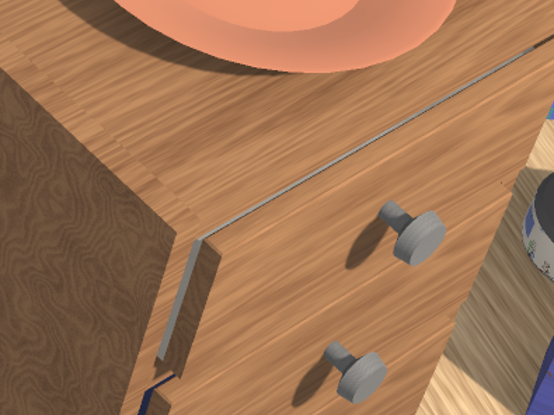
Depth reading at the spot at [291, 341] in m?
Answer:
~1.3 metres
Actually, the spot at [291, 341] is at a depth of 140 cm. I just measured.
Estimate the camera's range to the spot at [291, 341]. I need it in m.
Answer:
1.4 metres
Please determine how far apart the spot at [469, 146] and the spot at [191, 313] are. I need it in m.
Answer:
~0.19 metres
